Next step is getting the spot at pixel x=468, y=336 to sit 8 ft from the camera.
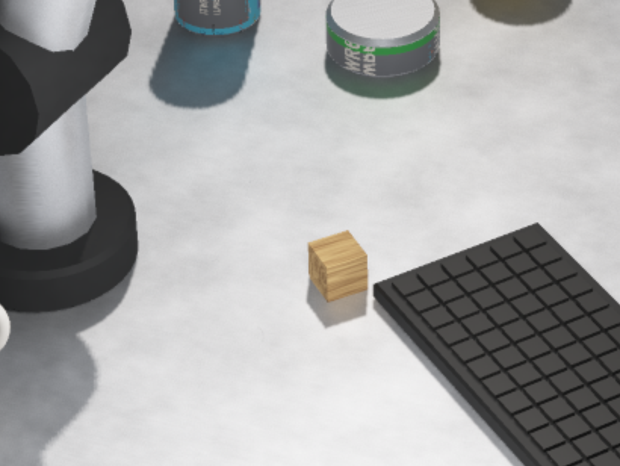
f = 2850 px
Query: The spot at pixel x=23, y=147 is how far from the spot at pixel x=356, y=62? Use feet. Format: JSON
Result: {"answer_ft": 1.2}
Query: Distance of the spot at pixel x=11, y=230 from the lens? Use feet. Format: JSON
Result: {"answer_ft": 6.2}
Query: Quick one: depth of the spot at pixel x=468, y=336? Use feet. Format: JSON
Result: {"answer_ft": 6.1}
